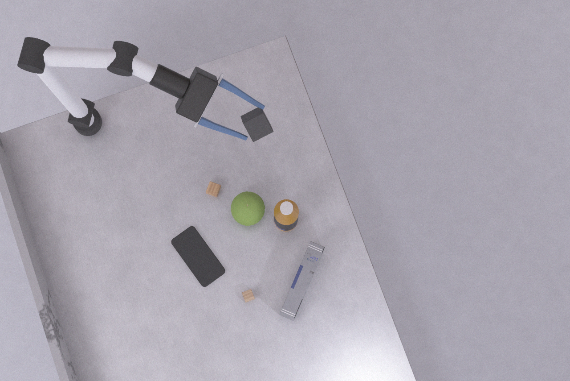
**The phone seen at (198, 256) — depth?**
Approximately 8.3 feet.

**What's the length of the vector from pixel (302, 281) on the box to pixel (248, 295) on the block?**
Approximately 0.5 feet.

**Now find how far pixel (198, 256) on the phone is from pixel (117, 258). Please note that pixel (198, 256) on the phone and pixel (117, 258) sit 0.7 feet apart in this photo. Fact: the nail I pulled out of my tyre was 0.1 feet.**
0.7 feet.

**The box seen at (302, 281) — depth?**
Approximately 8.6 feet.

